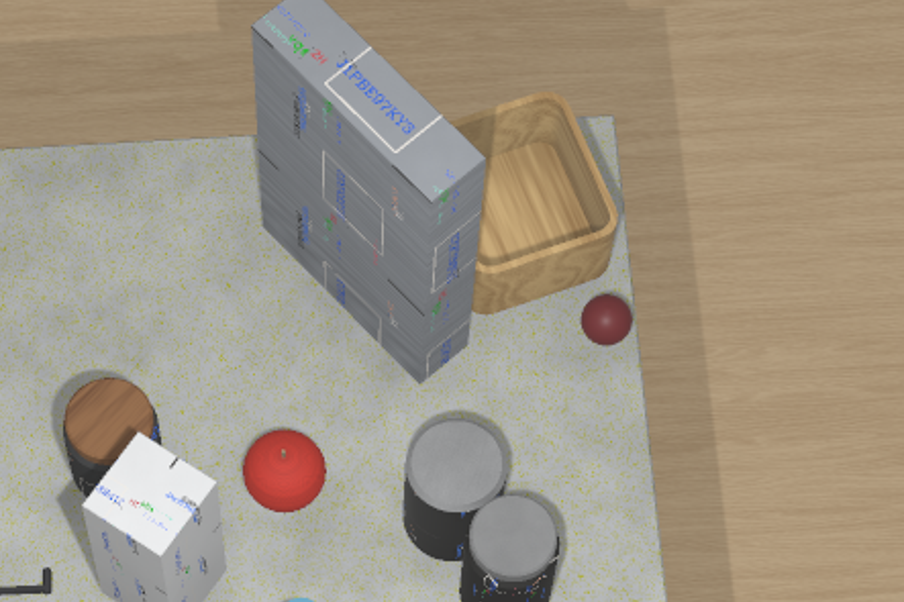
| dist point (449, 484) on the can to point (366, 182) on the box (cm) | 23 |
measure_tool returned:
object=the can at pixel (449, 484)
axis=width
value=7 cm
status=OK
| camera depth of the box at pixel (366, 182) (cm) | 200 |
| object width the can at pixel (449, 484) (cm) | 7 |
